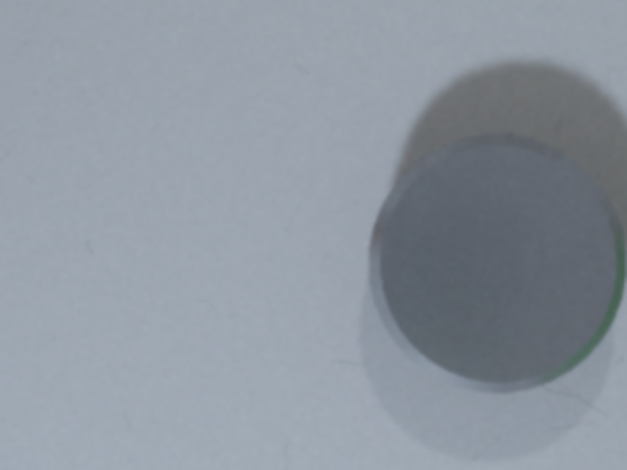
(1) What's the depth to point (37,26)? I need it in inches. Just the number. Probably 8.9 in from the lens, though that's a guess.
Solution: 16.9
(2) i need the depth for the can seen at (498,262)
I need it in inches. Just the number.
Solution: 14.9
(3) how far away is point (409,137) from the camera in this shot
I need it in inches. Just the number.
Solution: 16.3
